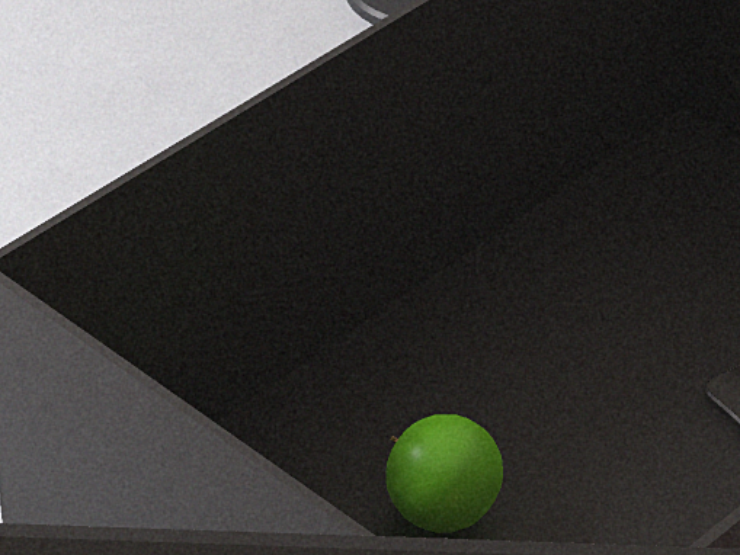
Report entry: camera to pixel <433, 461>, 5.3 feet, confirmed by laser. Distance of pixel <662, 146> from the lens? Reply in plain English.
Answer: The camera is 6.3 feet from pixel <662, 146>.
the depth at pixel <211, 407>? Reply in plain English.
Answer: The depth is 5.6 feet.
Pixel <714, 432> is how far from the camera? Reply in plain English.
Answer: Depth: 5.7 feet.
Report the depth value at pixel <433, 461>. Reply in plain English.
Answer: Depth: 5.3 feet.
